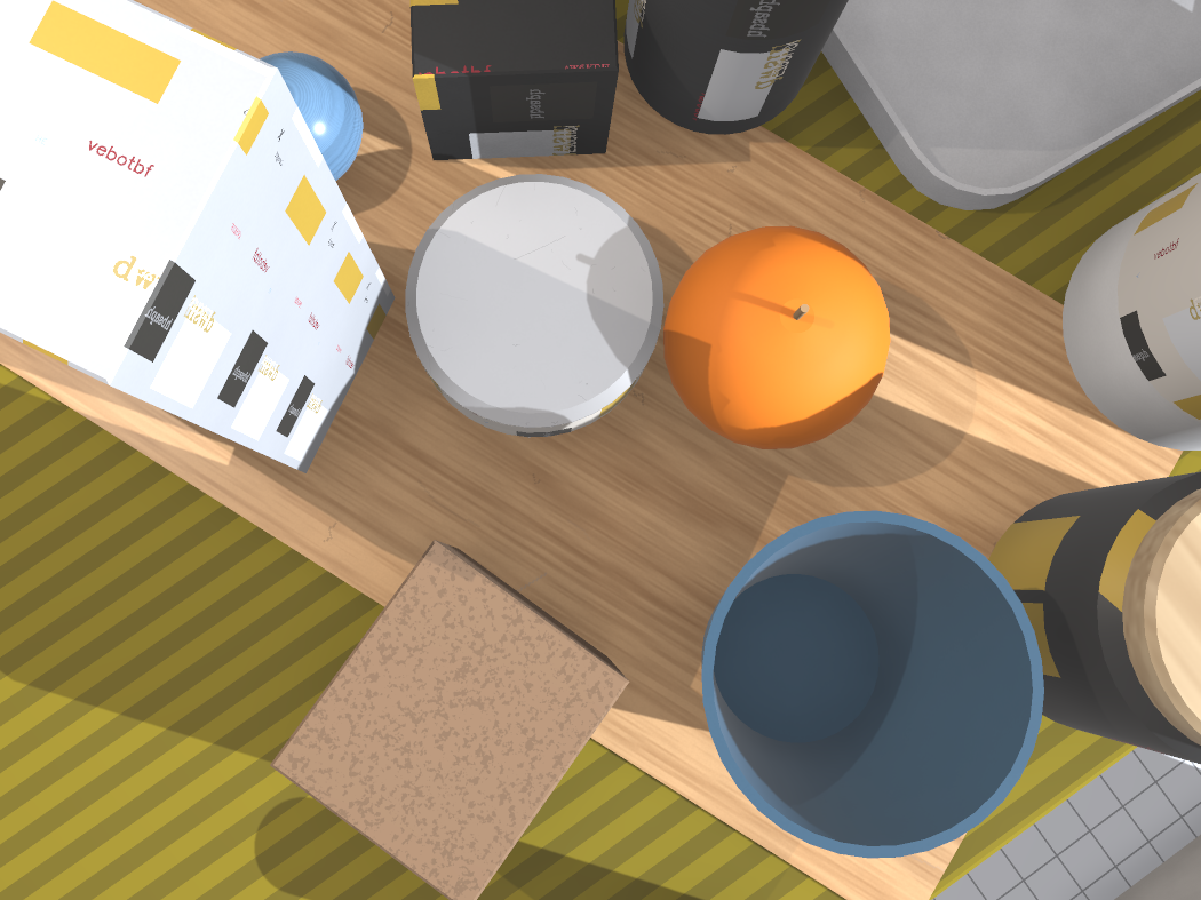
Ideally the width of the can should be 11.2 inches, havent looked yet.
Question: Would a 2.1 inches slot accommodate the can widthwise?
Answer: No

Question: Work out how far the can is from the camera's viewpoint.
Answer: About 15 inches.

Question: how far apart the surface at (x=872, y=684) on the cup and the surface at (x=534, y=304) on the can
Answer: 6.8 inches

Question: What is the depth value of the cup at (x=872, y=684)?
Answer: 15.7 inches or so.

